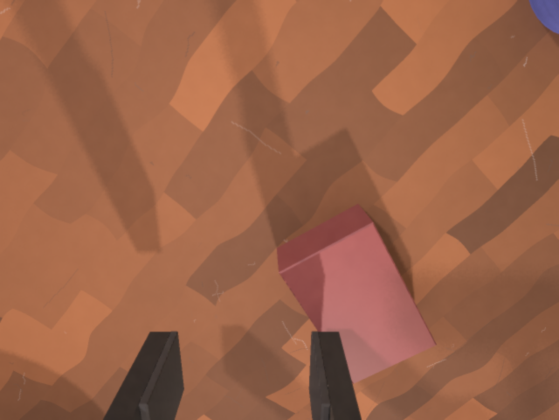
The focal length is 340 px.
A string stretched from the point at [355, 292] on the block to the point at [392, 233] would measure 2.9 cm.
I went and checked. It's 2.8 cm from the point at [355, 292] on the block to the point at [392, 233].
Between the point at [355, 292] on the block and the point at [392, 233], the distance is 2.8 cm.
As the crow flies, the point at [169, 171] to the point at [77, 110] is 3.2 cm.
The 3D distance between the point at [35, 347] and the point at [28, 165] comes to 7.3 cm.
